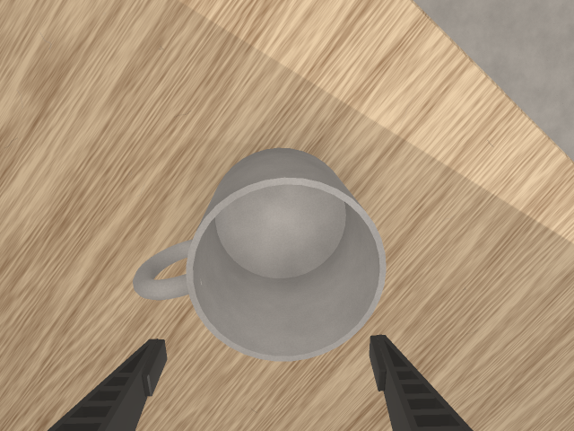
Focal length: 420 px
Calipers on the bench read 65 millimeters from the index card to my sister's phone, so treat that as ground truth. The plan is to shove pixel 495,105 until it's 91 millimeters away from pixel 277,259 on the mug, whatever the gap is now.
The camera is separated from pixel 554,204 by 287 millimeters.
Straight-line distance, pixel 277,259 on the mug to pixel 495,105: 174 millimeters.
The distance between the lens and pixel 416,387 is 130 millimeters.
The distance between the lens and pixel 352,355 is 315 millimeters.
